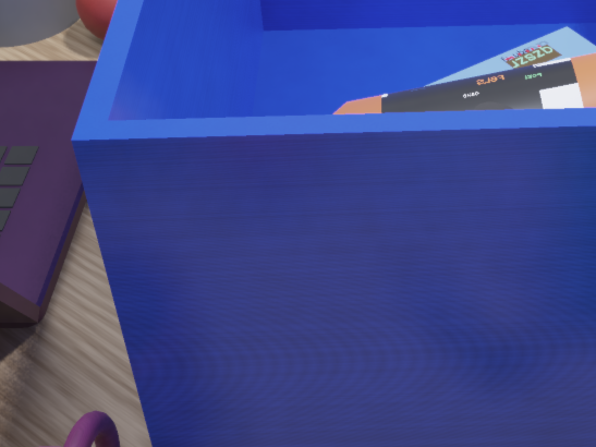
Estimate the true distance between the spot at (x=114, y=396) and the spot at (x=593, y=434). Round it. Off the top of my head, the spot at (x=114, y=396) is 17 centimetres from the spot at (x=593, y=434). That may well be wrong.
24 centimetres

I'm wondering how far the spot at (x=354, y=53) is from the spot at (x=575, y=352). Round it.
39 centimetres

